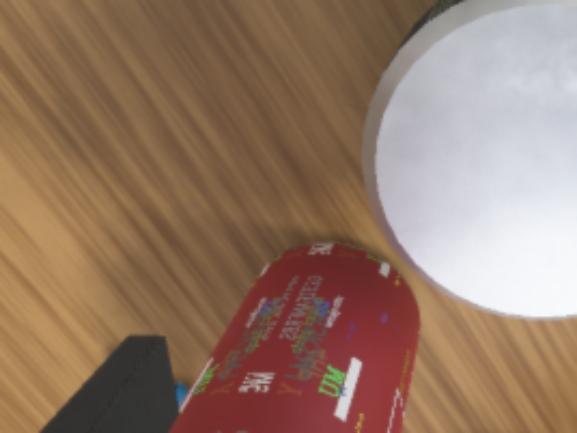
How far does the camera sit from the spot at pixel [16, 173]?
235 millimetres
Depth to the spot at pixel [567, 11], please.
133 millimetres
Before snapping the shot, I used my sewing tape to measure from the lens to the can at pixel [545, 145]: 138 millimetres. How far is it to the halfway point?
69 millimetres
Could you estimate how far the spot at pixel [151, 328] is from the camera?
233 millimetres
